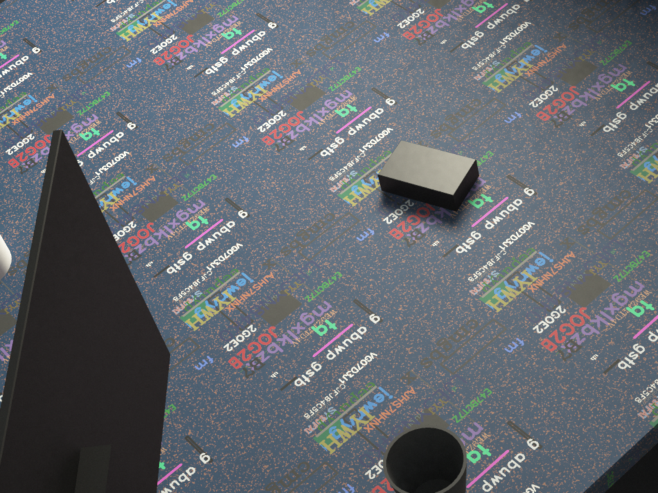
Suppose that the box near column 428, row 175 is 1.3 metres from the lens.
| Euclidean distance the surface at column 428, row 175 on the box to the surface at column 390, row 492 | 0.3 metres |
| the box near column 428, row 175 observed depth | 1.3 metres |
